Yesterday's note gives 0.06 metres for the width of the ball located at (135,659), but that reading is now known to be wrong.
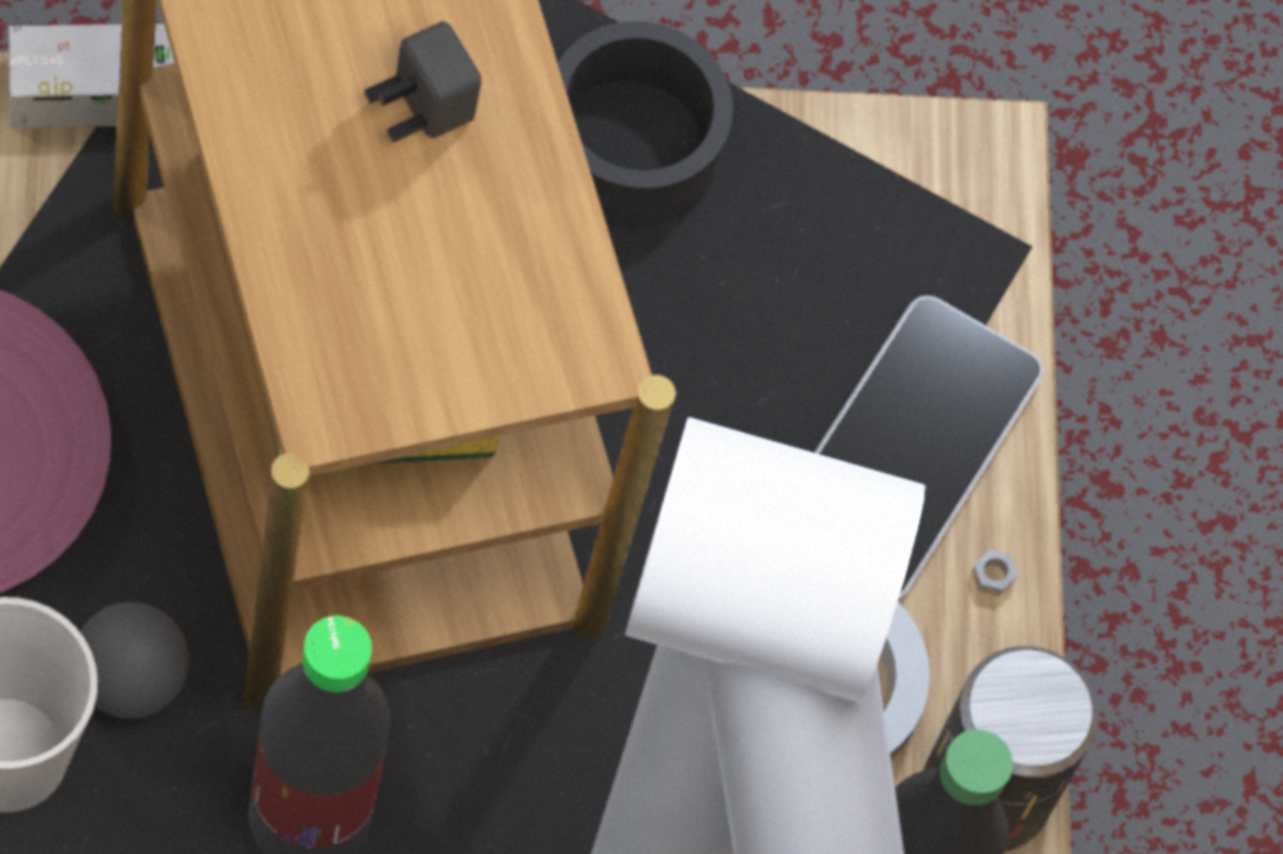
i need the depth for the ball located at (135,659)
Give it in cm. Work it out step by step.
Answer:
True span ≈ 4.5 cm
Edges: (96, 667), (187, 649)
Span in pixels = √((187 - 96)² + (667 - 649)²) = 93 px
Focal length ≈ 5080 px
Distance = focal length · true span / span in pixels = 5080 · 4.5 / 93 = 245.8 cm
